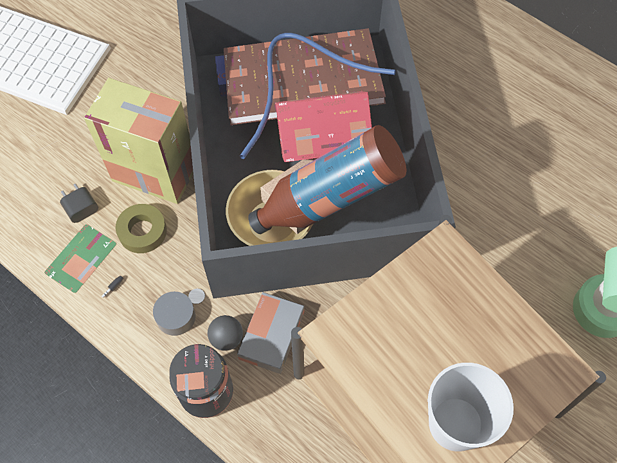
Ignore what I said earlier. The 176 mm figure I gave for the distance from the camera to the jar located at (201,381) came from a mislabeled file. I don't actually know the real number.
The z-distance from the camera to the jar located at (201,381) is 891 mm.
